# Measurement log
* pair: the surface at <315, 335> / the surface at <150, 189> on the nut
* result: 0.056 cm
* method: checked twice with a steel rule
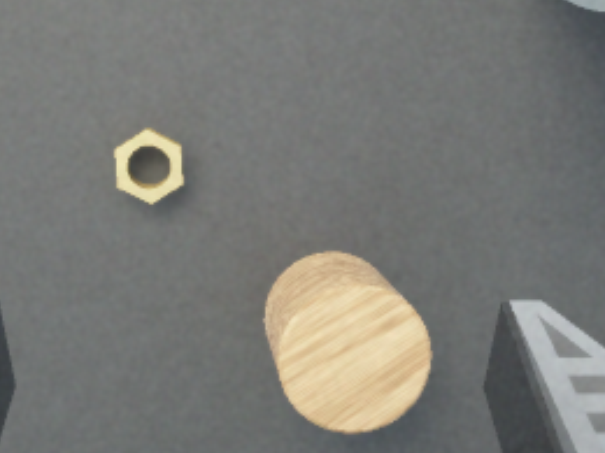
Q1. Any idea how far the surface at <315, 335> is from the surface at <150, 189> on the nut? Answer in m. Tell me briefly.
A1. 0.056 cm can't be right. It looks like about 0.056 m.

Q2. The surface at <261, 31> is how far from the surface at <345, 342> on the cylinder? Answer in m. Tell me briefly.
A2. Roughly 0.081 m.

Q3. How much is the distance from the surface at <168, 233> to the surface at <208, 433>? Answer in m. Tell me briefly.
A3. My estimate is 0.056 m.

